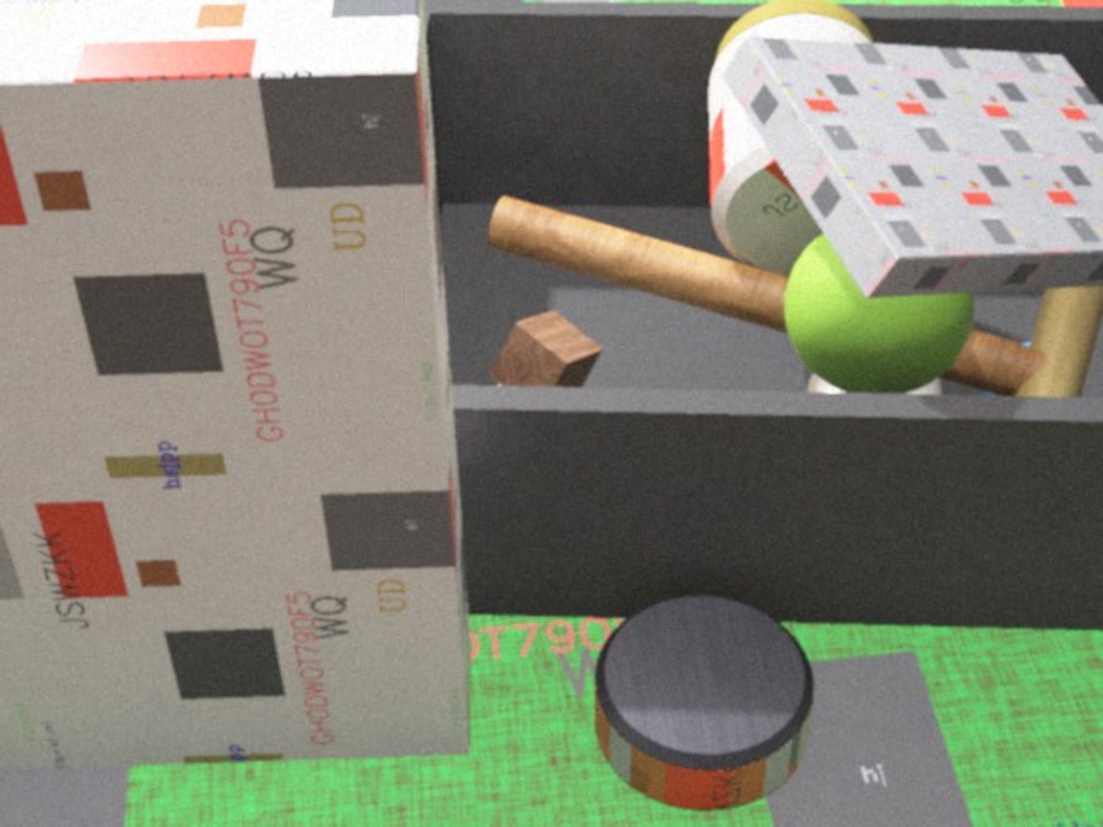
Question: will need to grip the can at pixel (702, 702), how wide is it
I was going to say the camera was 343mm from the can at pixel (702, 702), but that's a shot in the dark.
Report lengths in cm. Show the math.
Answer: Distance ≈ 68.0 cm
Endpoints: (595, 703), (812, 703)
Size in pixels = 812 − 595 = 217 px
Focal length ≈ 1780 px
True size = distance × size in pixels / focal length = 68.0 × 217 / 1780 = 8.3 cm
